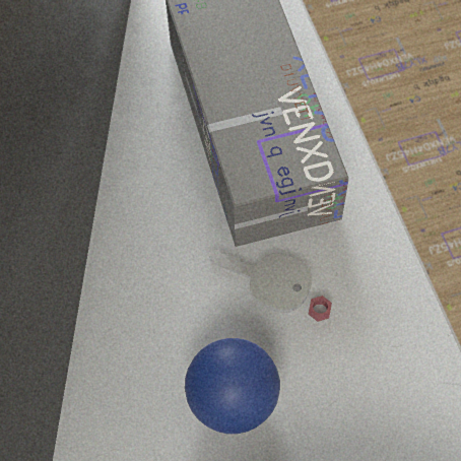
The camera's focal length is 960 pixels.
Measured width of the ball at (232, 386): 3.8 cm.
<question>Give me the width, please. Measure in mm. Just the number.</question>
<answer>38</answer>
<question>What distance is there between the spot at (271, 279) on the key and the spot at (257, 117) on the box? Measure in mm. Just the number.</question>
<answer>73</answer>
